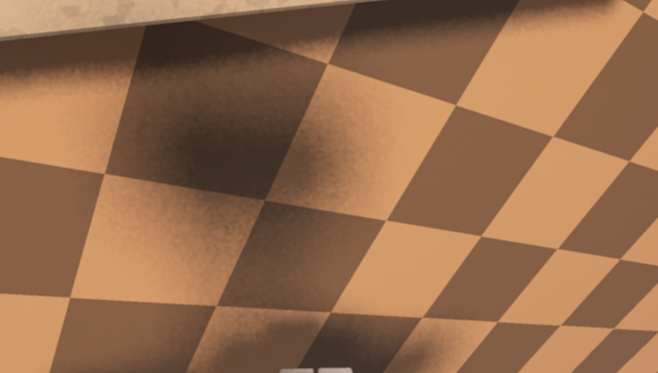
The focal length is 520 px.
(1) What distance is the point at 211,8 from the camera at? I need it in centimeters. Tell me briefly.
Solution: The camera is 7 centimetres from the point at 211,8.
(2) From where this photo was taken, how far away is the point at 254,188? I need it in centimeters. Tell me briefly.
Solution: The camera is 13 centimetres from the point at 254,188.
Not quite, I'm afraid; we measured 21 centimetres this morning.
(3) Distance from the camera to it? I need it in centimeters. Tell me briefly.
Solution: The stated value is 21 centimetres.
